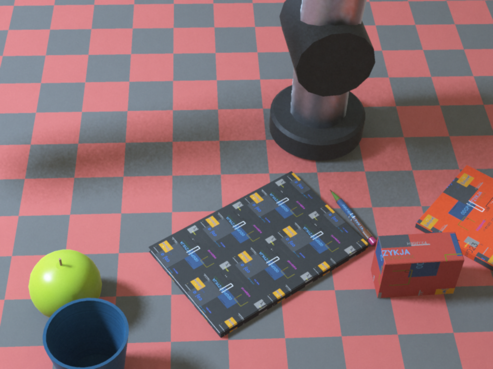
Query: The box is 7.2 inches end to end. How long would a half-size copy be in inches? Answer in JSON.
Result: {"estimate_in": 3.6}
